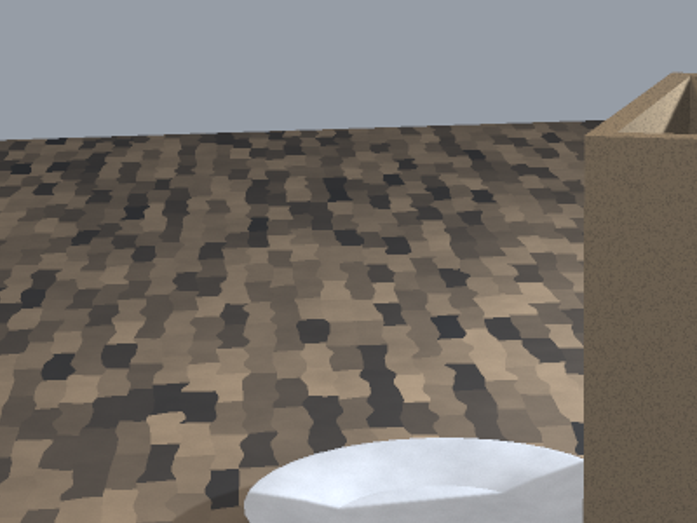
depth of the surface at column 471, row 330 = 1354 mm
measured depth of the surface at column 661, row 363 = 812 mm
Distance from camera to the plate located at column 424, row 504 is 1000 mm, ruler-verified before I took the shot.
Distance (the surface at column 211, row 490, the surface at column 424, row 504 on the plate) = 121 mm
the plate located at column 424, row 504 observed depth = 1000 mm
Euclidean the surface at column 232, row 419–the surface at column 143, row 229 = 576 mm
